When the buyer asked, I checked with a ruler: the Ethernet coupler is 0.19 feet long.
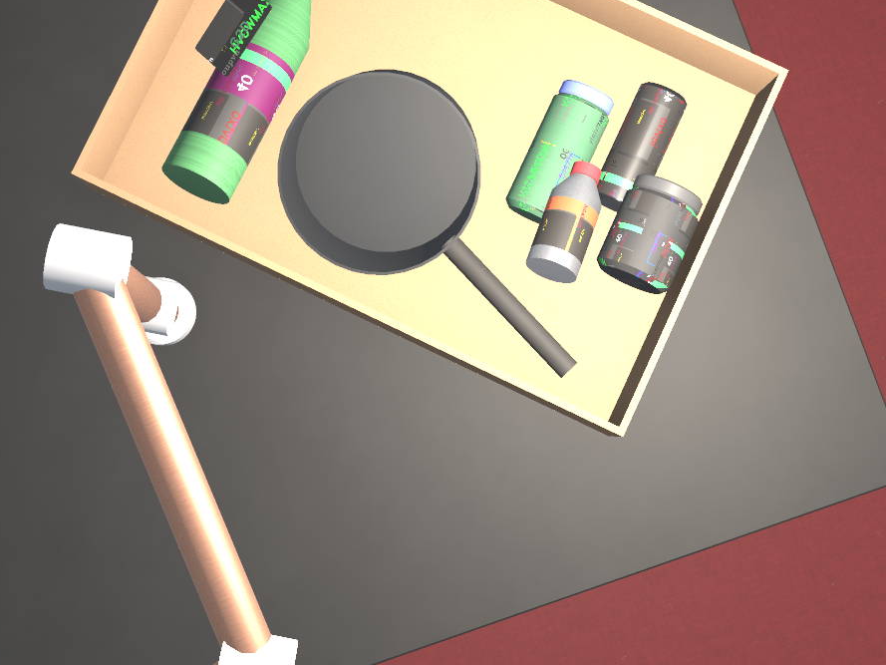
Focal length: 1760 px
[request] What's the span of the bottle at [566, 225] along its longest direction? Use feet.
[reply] 0.4
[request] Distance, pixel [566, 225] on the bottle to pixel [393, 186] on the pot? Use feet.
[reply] 0.7
